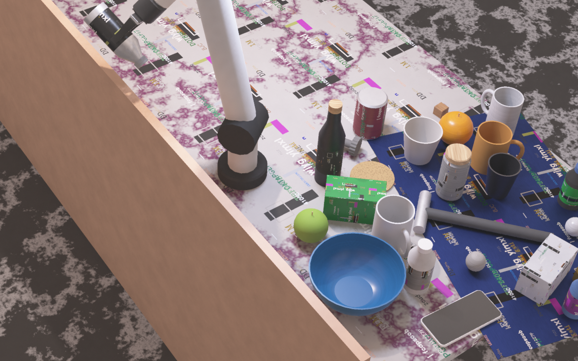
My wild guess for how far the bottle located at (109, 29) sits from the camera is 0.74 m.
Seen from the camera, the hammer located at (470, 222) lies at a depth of 2.09 m.
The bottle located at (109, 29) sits 1.98 m from the camera.
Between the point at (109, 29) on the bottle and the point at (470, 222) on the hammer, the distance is 0.88 m.
